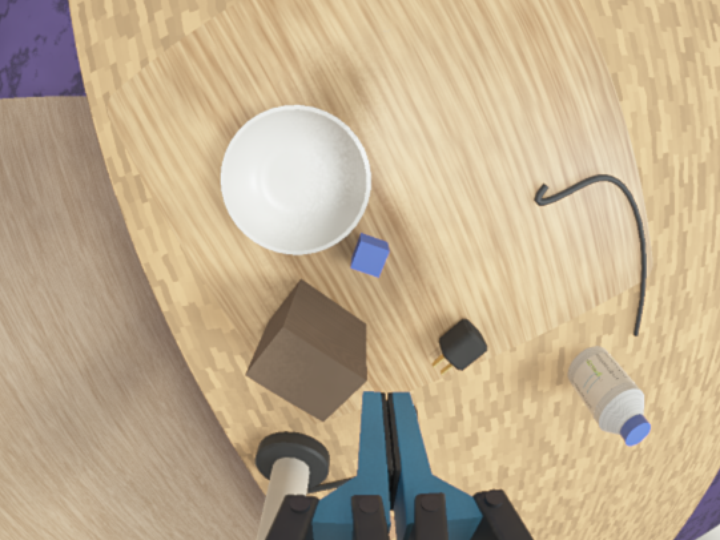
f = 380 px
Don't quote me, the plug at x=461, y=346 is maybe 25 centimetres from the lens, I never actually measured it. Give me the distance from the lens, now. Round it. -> Approximately 32 centimetres
